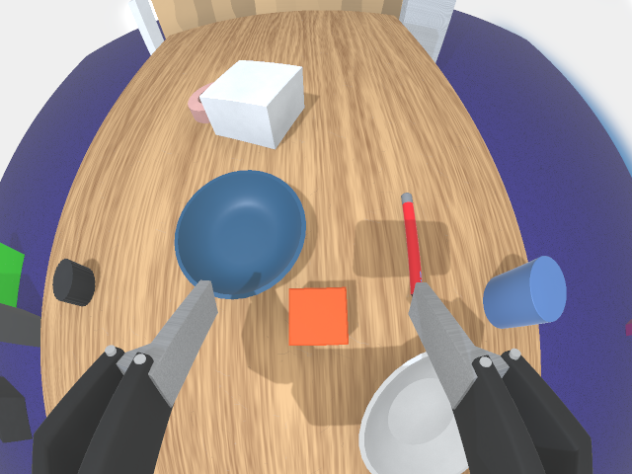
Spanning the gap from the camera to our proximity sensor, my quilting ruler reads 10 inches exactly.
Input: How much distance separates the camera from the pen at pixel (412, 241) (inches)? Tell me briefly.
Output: 6.7 inches, roughly.
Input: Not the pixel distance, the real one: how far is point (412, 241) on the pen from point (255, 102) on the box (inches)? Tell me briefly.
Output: My estimate is 6.2 inches.
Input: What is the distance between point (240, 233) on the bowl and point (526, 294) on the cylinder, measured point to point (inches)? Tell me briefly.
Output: ~8 inches
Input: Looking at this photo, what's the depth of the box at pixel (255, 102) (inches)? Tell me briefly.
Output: 6.6 inches.
